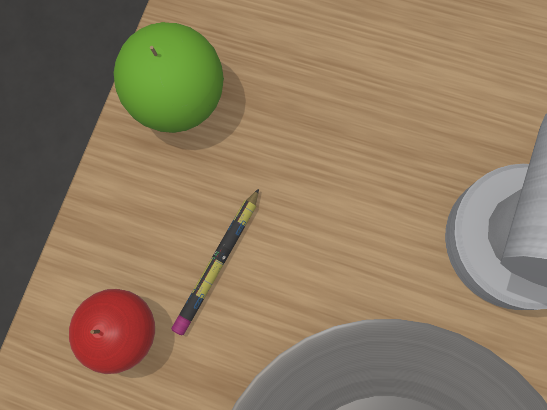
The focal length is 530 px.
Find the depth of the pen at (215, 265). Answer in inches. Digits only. 16
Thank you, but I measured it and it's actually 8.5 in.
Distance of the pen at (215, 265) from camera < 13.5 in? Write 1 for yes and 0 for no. 1
